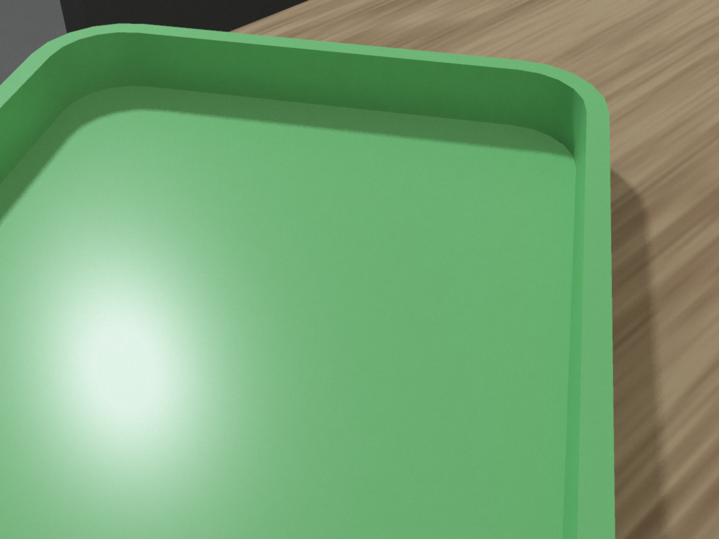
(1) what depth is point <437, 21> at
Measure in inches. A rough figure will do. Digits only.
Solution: 17
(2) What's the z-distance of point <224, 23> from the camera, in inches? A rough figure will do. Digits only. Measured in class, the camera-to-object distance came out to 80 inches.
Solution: 80
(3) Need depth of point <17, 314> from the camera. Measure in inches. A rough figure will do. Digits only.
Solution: 11
